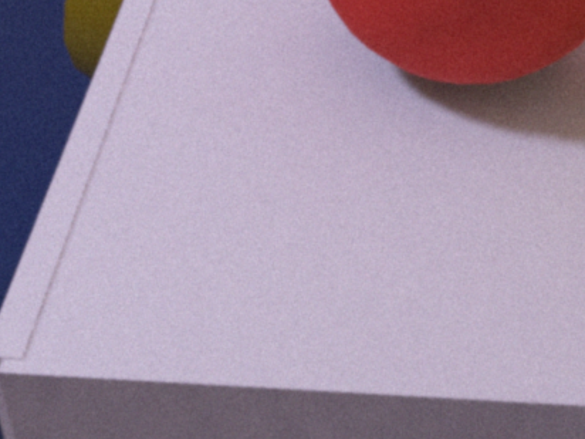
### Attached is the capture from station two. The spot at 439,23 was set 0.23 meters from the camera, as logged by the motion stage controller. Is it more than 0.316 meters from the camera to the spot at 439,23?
nope

